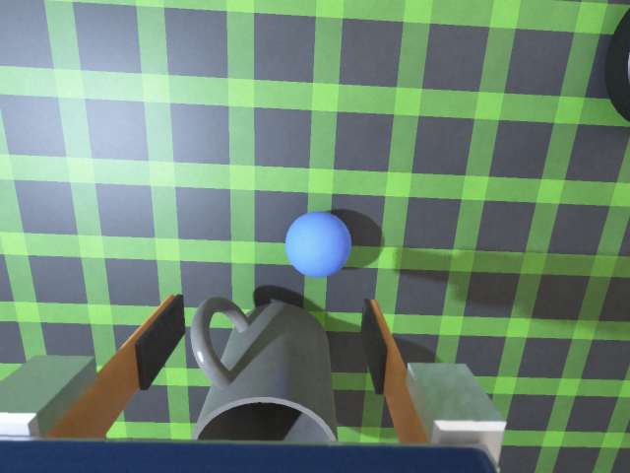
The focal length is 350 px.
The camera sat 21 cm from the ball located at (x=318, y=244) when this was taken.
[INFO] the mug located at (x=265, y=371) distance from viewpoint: 18.9 cm
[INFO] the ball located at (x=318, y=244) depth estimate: 21 cm
